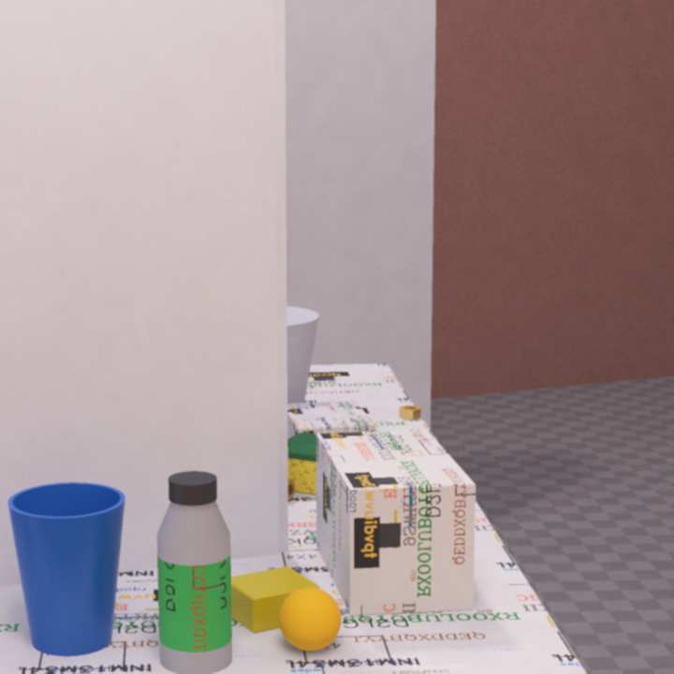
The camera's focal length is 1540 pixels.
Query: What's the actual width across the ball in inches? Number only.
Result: 1.5
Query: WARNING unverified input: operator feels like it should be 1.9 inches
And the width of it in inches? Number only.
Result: 1.5
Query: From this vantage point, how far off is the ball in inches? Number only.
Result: 37.8
